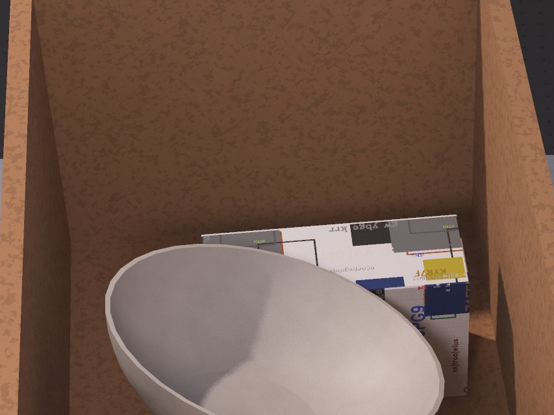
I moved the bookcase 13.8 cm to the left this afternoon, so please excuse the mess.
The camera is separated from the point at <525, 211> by 117.6 cm.
